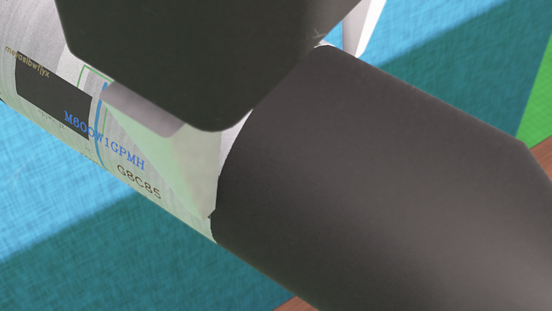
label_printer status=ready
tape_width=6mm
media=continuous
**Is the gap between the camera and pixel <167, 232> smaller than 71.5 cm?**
No.

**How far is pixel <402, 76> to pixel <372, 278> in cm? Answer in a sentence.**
The segment joining pixel <402, 76> and pixel <372, 278> has a length of 82.8 cm.

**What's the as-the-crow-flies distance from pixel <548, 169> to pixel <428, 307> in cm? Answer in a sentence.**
As the crow flies, pixel <548, 169> to pixel <428, 307> is 50.2 cm.

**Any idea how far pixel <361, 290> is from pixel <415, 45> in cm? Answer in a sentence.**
The Euclidean distance from pixel <361, 290> to pixel <415, 45> measures 80.4 cm.

